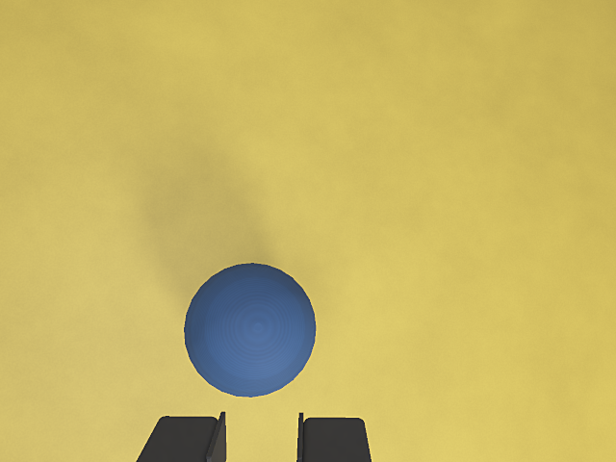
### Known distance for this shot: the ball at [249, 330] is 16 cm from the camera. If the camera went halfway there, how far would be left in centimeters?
That would be 8 cm.

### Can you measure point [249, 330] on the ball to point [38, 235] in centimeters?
Straight line: 11 cm.

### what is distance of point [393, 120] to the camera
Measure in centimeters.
That's 25 cm.

